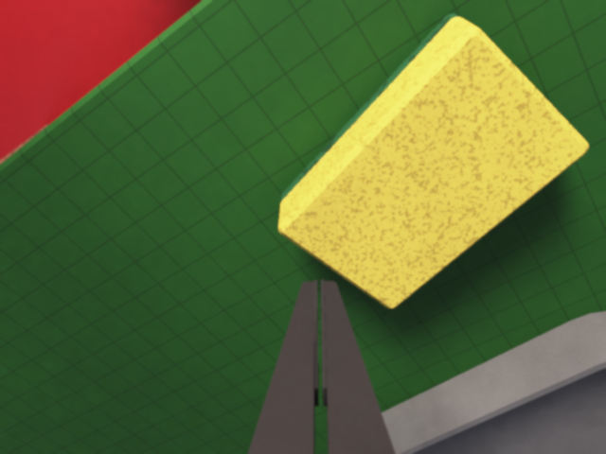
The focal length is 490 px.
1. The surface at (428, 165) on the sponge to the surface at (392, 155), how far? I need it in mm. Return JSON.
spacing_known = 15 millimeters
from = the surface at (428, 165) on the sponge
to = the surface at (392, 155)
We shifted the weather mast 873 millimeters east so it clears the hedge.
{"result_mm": 15}
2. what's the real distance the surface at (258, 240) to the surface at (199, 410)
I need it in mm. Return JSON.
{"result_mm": 139}
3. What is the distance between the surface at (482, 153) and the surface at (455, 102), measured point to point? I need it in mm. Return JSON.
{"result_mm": 24}
